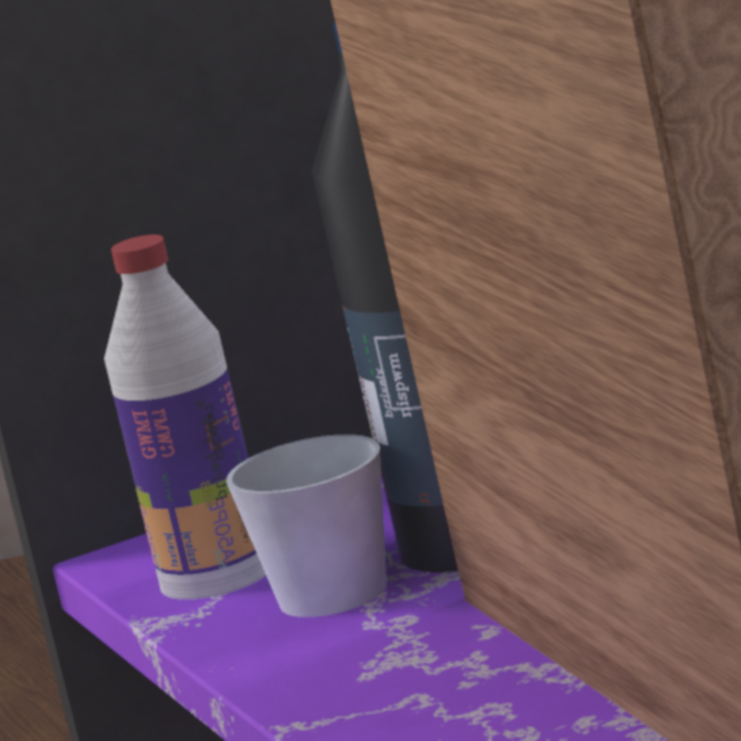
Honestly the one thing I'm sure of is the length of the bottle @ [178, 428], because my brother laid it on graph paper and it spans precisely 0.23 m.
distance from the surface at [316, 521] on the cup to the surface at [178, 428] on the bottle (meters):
0.13
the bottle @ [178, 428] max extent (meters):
0.23
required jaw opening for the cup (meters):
0.08
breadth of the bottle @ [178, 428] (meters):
0.07
